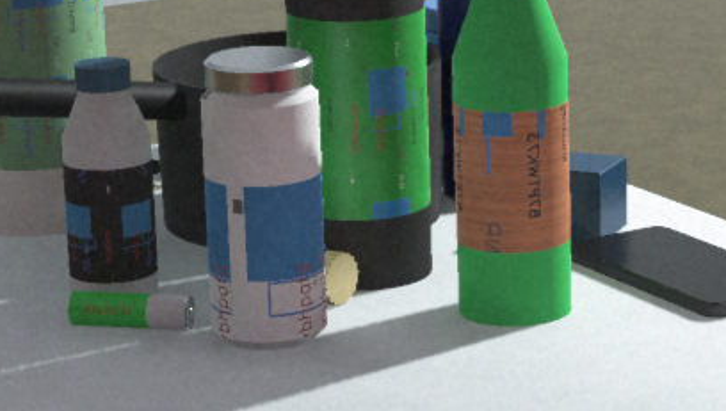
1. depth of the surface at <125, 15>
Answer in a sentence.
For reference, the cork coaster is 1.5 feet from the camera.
Seen from the camera, the surface at <125, 15> lies at a depth of 21.5 feet.
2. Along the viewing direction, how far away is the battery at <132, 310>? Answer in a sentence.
Seen from the camera, the battery at <132, 310> lies at a depth of 5.2 feet.
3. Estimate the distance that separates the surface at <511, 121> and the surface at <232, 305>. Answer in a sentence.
A string stretched from the surface at <511, 121> to the surface at <232, 305> would measure 0.6 feet.
